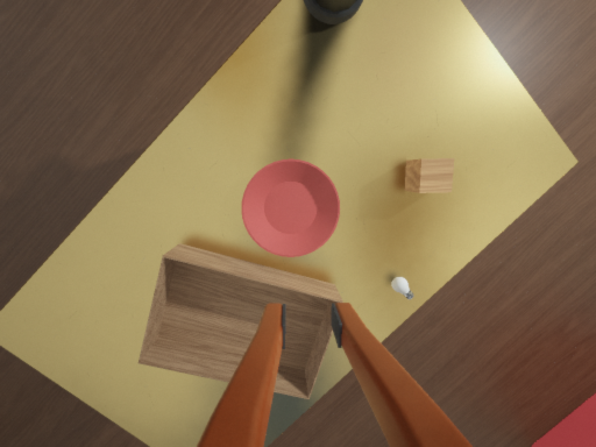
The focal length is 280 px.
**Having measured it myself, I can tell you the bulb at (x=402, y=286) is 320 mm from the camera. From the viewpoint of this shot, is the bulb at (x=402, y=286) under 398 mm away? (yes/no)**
yes

